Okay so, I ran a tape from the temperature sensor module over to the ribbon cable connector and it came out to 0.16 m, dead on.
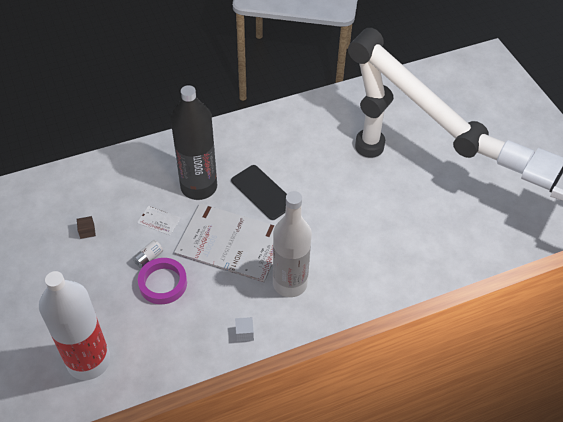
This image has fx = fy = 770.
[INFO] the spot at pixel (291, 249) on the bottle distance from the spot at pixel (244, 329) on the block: 0.2 m
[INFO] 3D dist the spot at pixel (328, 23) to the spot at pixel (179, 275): 1.38 m
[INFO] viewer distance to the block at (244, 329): 1.56 m
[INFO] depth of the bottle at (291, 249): 1.5 m
